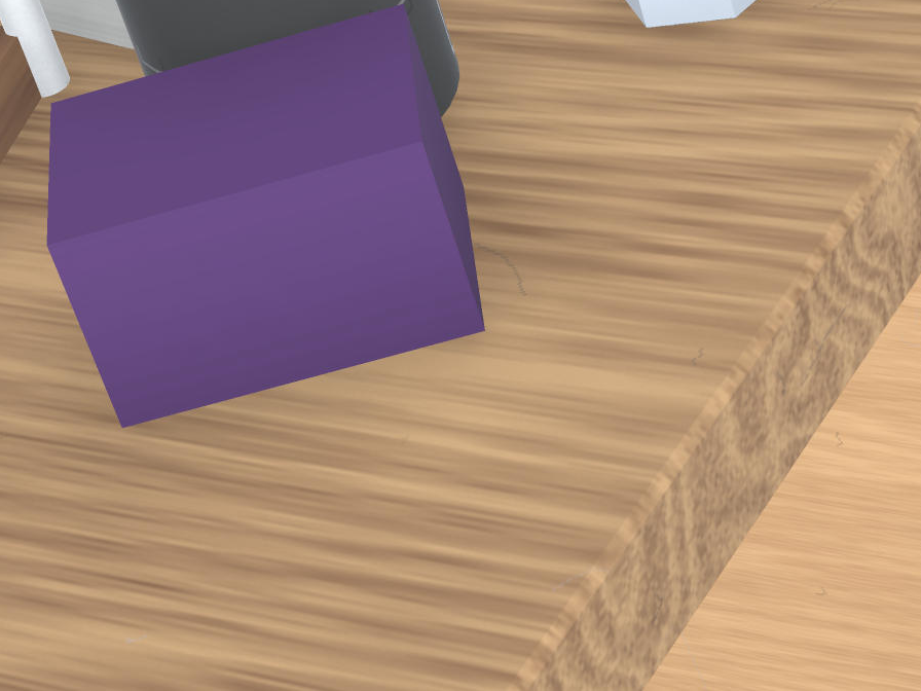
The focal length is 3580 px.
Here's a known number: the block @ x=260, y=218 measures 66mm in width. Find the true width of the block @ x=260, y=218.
66mm
